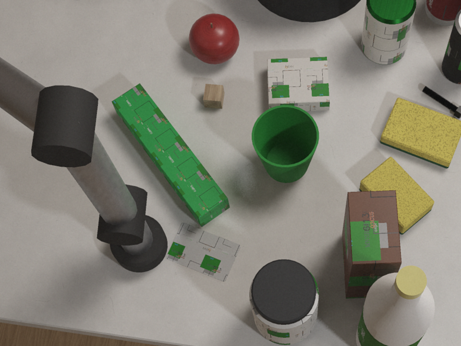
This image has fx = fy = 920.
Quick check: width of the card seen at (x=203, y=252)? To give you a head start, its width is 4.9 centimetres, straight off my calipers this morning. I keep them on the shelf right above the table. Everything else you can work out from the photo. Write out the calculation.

Actual span = 4.9 cm, as given
Answer: 4.9 cm
